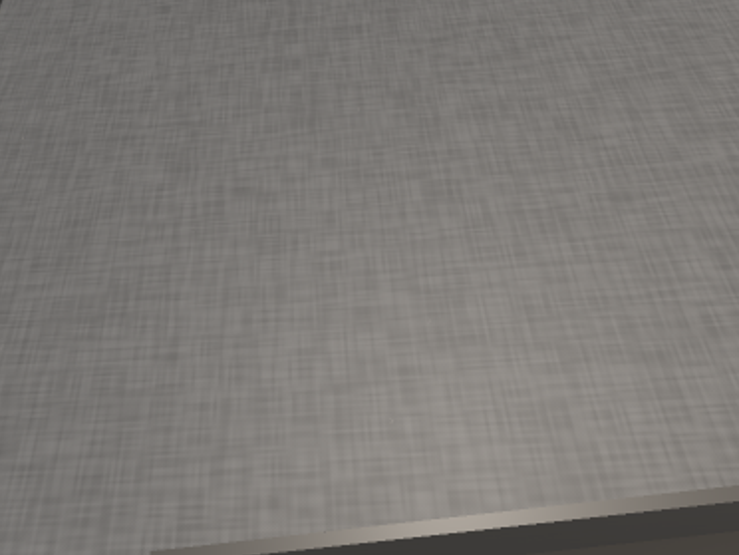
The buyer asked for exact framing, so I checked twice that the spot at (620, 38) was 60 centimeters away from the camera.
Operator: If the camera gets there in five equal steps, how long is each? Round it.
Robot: 12 centimeters
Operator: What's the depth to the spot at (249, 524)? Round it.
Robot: 38 centimeters
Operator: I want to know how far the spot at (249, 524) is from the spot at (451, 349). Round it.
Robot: 14 centimeters
